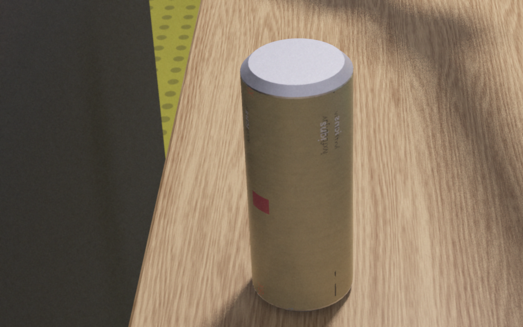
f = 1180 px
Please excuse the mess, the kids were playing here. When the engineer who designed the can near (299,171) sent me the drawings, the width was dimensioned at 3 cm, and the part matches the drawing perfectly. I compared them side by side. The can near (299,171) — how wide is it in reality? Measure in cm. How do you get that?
True span ≈ 3.0 cm, as given
There's nothing to calculate: the width is 3.0 cm.
